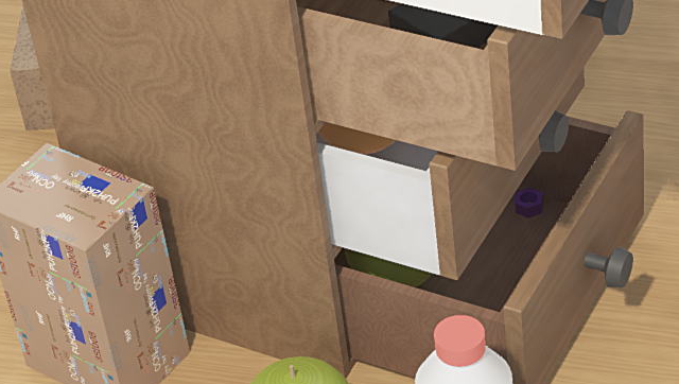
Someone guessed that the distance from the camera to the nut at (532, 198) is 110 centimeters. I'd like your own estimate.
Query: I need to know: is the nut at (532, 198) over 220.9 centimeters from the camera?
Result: No
